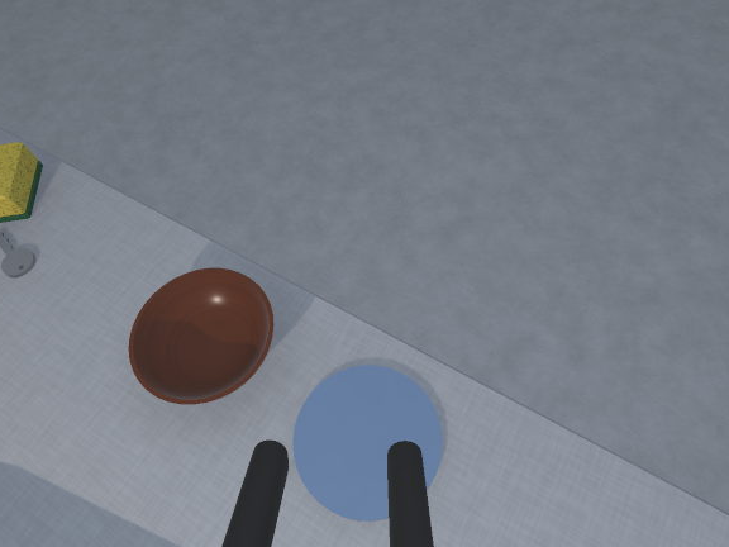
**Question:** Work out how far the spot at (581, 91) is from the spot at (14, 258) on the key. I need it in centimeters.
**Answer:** 145.5

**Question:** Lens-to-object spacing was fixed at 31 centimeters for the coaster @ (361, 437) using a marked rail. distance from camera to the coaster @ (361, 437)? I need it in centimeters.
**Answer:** 31

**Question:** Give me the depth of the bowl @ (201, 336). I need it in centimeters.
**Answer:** 35

